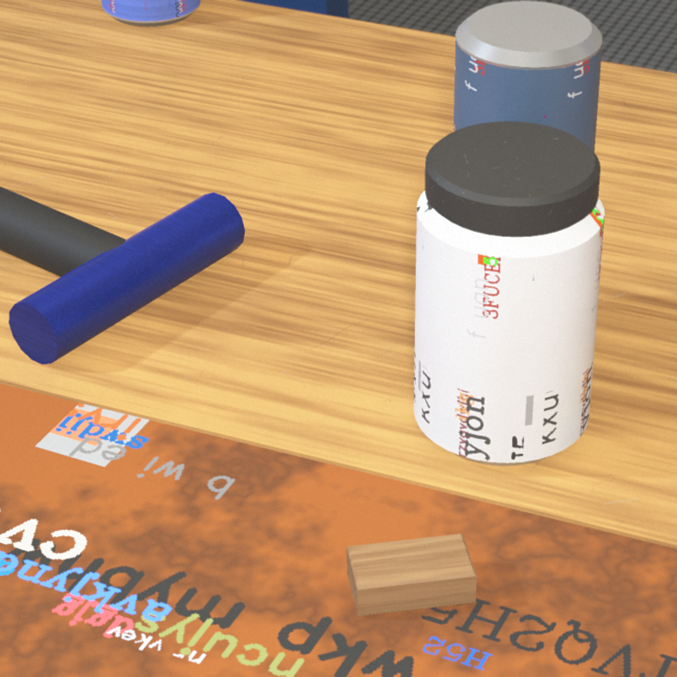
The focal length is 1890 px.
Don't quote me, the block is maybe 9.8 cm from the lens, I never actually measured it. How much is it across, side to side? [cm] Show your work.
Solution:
Distance: about 62.3 cm
Edges: (407, 540), (415, 609)
Span in pixels = sqrt((415 - 407)^2 + (609 - 540)^2) = 69 px
Physical span = distance * span in pixels / focal length = 62.3 * 69 / 1890 = 2.3 cm
